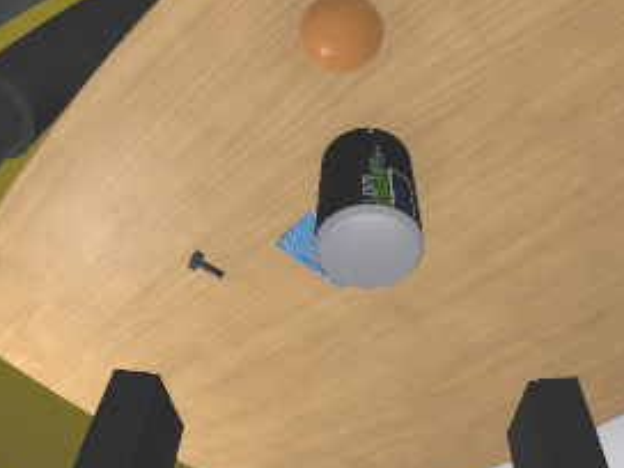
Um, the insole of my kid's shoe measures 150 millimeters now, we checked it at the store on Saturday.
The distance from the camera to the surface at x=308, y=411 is 674 millimeters.
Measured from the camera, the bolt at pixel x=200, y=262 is 483 millimeters away.
